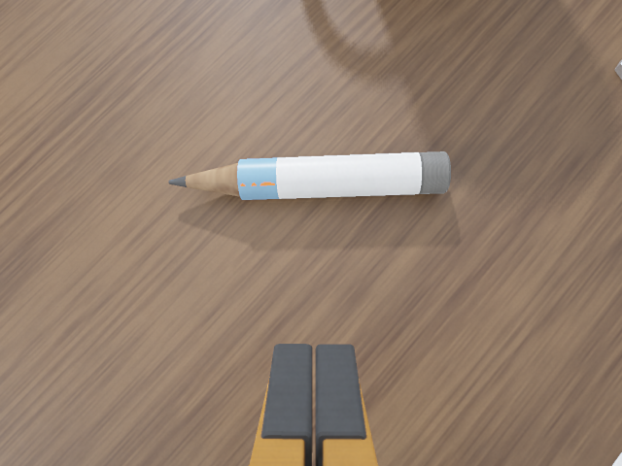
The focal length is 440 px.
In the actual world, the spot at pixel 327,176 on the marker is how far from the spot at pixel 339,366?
Around 0.099 m.
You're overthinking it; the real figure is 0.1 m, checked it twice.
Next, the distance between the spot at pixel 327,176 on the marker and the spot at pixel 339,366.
0.1 m.
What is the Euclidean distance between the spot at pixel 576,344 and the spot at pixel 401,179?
Around 0.101 m.
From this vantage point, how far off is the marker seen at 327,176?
Around 0.19 m.
